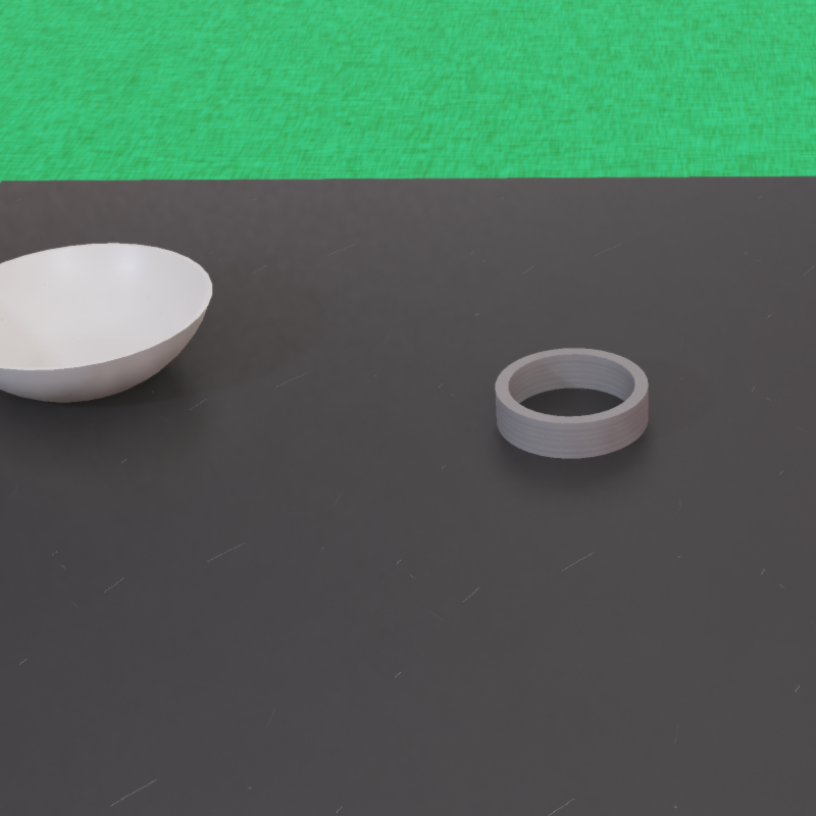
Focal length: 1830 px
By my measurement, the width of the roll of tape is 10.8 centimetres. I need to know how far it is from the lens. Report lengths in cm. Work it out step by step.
Real span ≈ 10.8 cm (as stated)
Endpoints: (496, 403), (647, 403)
Span in the image = 647 - 496 = 151 px
Depth = focal length * real span / span in the image = 1830 * 10.8 / 151 = 130.9 cm
